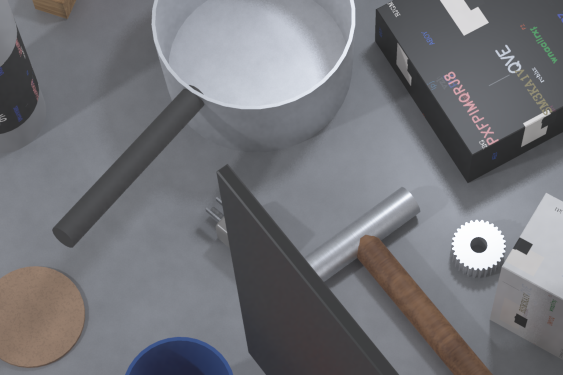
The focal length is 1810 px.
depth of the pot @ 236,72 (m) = 1.6
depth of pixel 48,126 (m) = 1.6
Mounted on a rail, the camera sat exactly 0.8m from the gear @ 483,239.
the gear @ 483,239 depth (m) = 0.8
